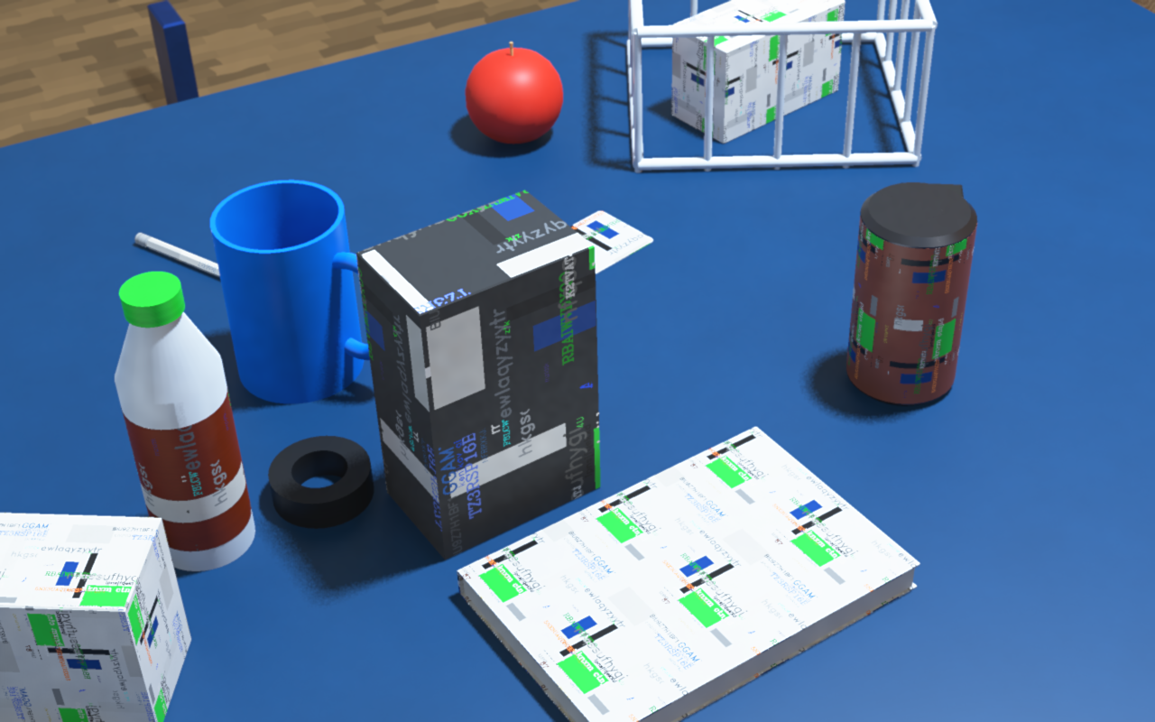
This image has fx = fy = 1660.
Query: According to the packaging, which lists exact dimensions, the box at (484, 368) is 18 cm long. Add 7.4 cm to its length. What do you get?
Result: That would be 25.4 cm.
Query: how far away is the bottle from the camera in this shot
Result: Depth: 84.7 cm.
